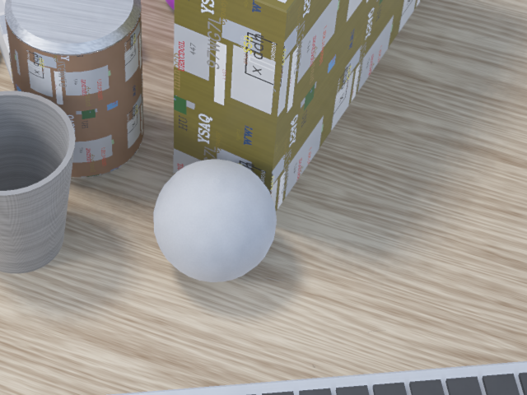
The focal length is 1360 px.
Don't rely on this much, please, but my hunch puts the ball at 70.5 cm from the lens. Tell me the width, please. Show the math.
Depth ≈ 72.4 cm
Endpoints: (154, 220), (276, 220)
Size in pixels = 276 - 154 = 122 px
True size = depth · size in pixels / focal length = 72.4 · 122 / 1360 = 6.5 cm
